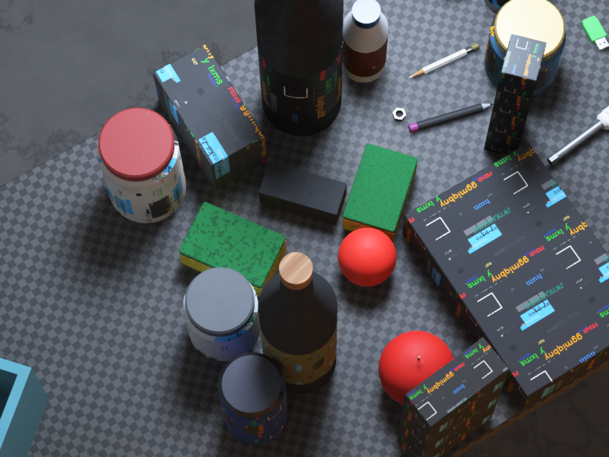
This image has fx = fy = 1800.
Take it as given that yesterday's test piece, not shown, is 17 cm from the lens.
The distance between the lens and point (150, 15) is 276 cm.
